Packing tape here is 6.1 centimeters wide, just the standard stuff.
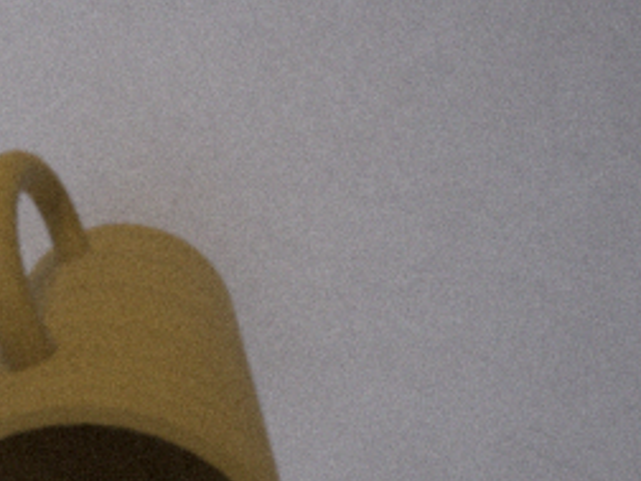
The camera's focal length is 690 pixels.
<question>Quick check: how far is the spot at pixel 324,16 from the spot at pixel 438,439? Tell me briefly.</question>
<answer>They're about 14.6 centimeters apart.</answer>
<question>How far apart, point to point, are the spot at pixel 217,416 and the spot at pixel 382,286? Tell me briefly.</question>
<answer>The distance is about 12.1 centimeters.</answer>
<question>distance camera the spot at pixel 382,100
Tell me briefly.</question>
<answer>It's about 22.1 centimeters away.</answer>
